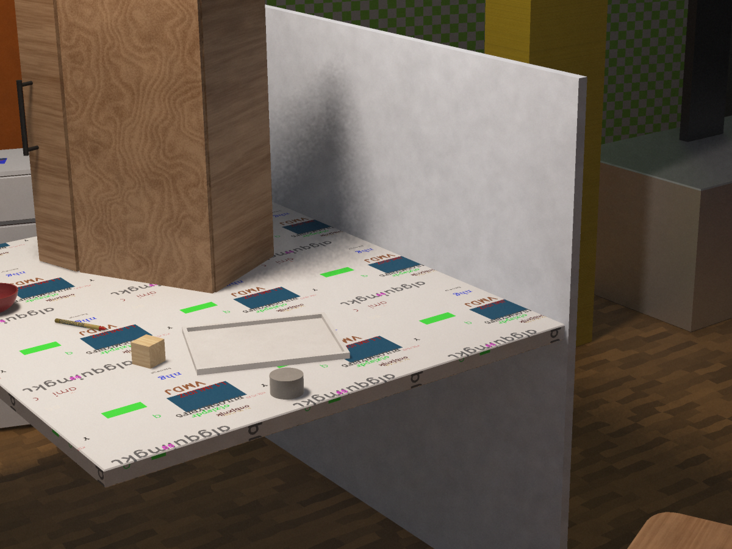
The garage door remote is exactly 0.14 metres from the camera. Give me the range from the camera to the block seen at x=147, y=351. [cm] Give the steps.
Physical span ~ 5.7 cm
Opposite edges: (131, 352), (164, 350)
Span in the image = sqrt((164 - 131)**2 + (352 - 350)**2) = 33 px
Focal length ~ 1400 px
Depth = focal length * physical span / span in the image = 1400 * 5.7 / 33 = 241.8 cm
